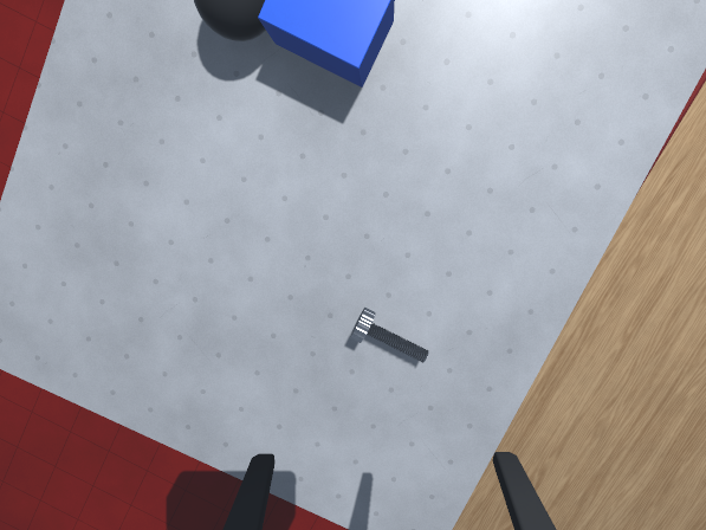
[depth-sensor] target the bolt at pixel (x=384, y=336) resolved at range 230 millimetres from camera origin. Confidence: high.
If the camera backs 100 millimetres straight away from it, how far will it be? 330 millimetres
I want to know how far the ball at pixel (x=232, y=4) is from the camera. roughly 190 millimetres
